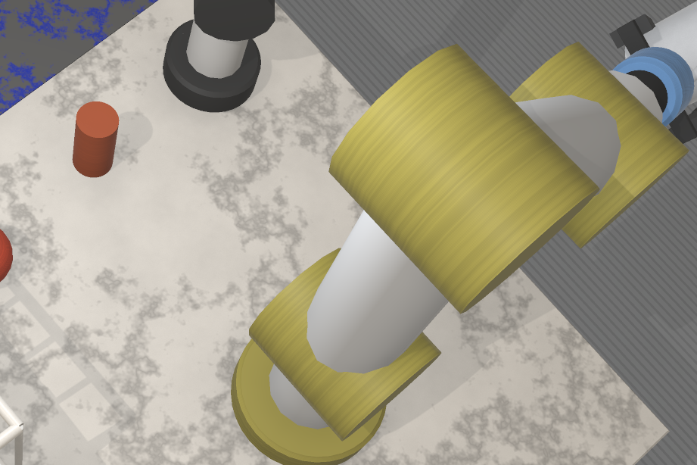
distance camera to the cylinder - 40.6 in
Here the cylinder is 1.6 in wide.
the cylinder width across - 1.6 in
